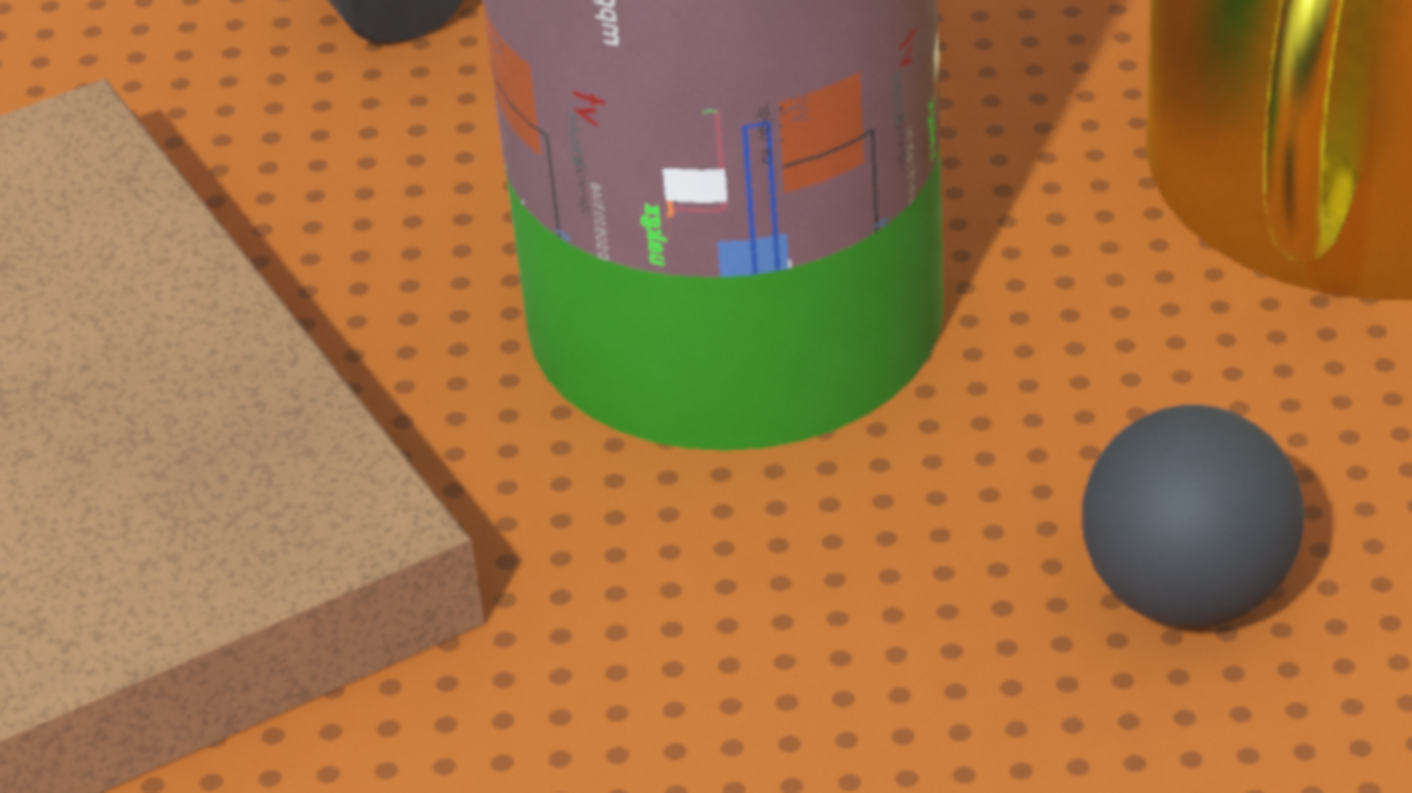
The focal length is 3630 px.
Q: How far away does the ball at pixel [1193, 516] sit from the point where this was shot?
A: It's about 0.582 metres away.
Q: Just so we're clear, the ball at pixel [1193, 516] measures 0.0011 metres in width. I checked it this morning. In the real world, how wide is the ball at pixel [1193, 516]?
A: I think there's been a mix-up: it looks like 0.036 metres, not 0.0011 metres.
